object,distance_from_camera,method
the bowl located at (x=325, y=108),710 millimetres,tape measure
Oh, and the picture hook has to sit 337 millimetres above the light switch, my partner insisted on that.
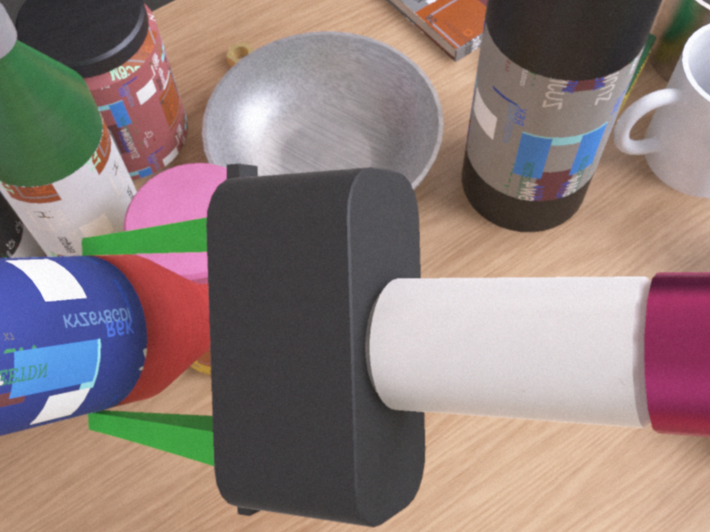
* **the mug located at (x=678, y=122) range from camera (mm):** 620
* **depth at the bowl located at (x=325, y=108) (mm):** 710
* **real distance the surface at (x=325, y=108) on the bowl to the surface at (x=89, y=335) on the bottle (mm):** 426
